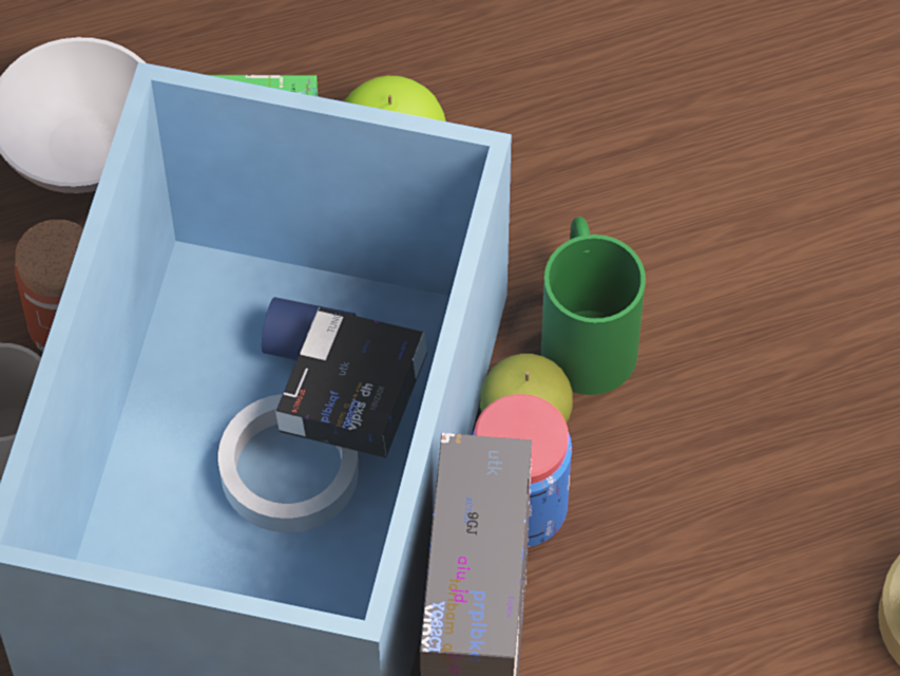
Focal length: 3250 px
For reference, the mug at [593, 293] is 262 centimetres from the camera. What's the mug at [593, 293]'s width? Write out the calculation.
Distance from the camera ≈ 262.0 cm (as stated)
Opposite edges: (544, 301), (641, 311)
Size in the image = sqrt((641 - 544)^2 + (311 - 301)^2) = 98 px
Real size = distance from the camera * size in the image / focal length = 262.0 * 98 / 3250 = 7.9 cm
